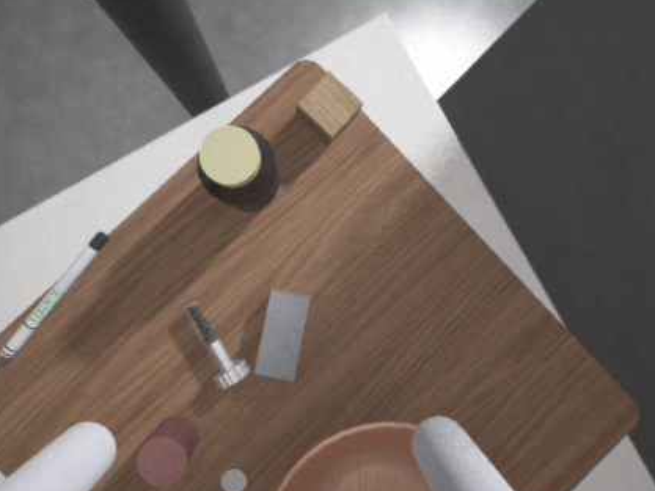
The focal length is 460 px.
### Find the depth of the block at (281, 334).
Roughly 32 cm.

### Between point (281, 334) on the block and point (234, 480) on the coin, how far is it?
Roughly 11 cm.

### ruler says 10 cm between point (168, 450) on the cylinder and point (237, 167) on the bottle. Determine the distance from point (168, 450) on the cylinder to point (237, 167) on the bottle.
10 cm.

